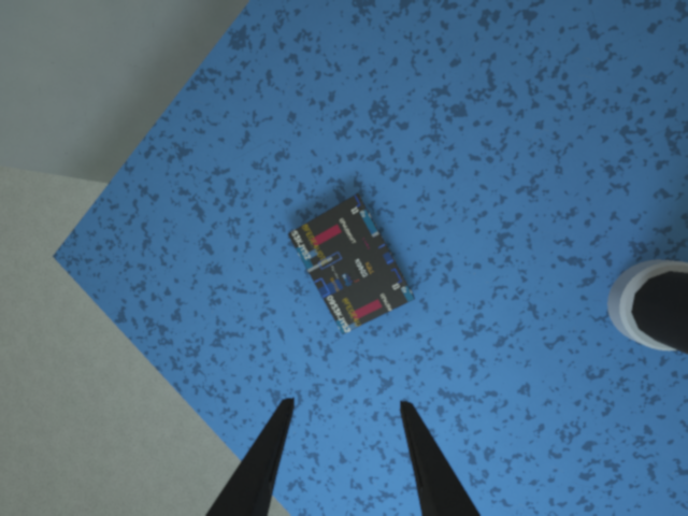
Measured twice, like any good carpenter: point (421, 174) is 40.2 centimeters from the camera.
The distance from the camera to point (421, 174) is 40.2 centimeters.
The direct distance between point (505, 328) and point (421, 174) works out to 23.6 centimeters.
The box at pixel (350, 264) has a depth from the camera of 39.8 centimeters.
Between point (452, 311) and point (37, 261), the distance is 221.6 centimeters.
